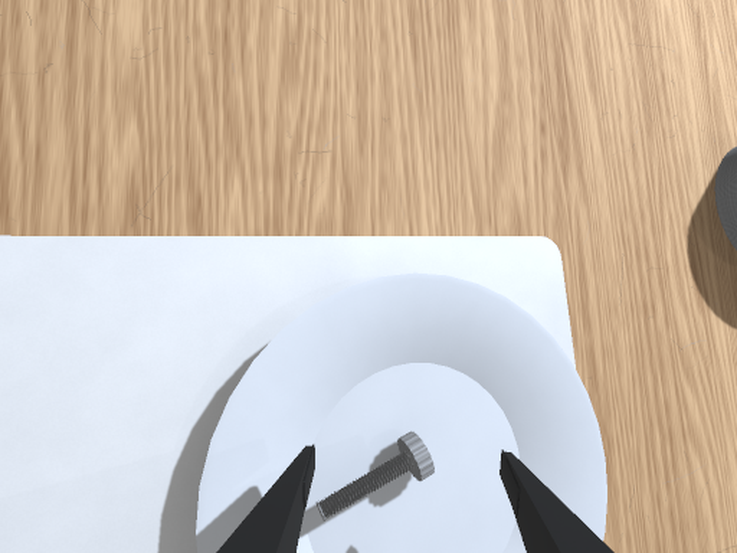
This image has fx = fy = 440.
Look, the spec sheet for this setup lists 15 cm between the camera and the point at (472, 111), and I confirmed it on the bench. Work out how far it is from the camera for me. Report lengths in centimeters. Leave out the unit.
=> 15
